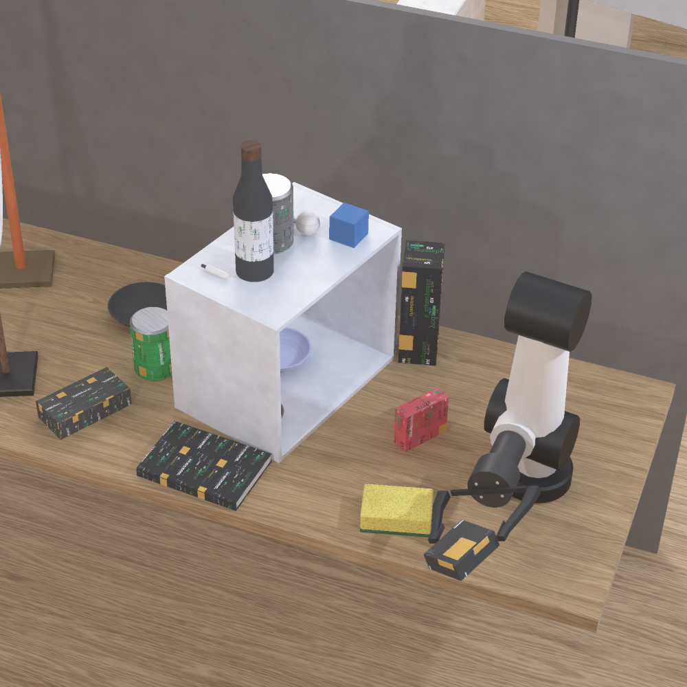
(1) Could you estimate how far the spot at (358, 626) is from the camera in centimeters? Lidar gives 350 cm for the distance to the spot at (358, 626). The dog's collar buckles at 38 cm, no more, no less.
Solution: 350 cm
